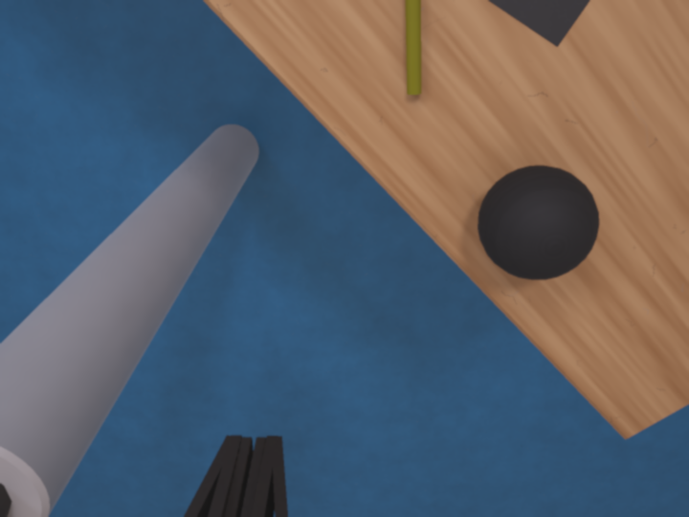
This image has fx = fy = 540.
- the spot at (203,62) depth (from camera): 90.1 cm
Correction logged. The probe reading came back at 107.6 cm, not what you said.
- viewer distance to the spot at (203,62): 107.6 cm
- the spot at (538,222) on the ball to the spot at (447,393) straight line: 126.8 cm
